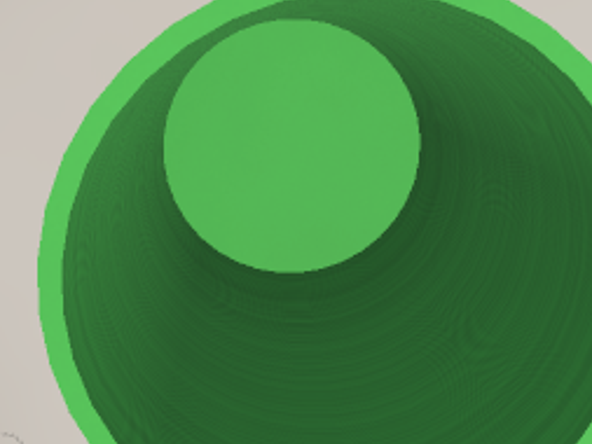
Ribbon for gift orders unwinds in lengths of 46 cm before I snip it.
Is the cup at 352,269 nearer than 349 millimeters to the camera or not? yes
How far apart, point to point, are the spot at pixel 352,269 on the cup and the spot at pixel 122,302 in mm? 72
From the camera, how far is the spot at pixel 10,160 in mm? 269
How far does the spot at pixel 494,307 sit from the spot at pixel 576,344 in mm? 28
